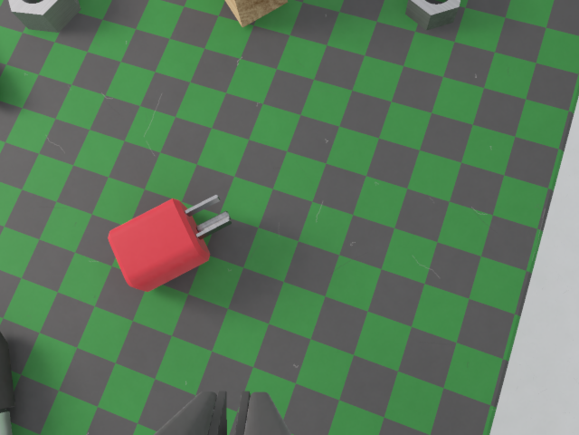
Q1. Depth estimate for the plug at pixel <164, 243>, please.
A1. Somewhere near 24 cm.

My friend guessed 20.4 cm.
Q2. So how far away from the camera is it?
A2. Roughly 24 cm from the viewpoint.

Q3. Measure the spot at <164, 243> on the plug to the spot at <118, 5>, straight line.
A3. Approximately 15.2 cm.

